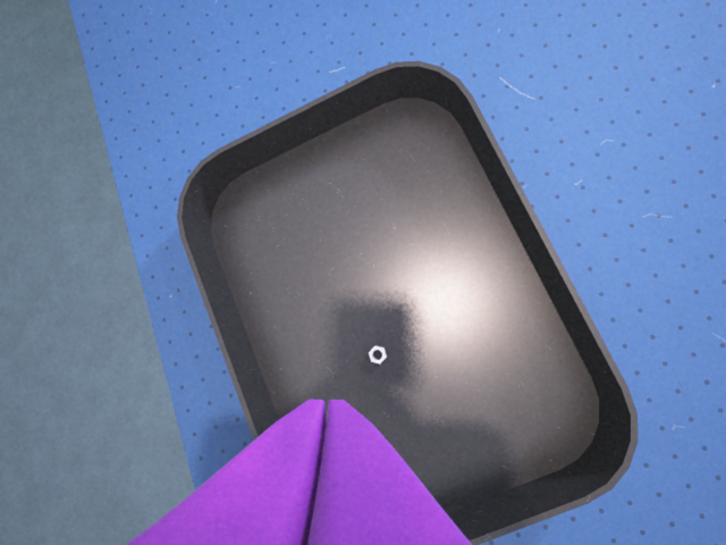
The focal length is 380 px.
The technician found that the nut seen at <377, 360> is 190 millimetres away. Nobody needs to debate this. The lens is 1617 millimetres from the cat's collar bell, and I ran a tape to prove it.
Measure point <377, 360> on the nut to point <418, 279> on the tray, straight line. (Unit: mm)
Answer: Approximately 46 millimetres.
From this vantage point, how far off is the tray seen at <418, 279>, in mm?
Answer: Approximately 196 millimetres.
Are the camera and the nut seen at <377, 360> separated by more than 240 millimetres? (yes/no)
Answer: No.
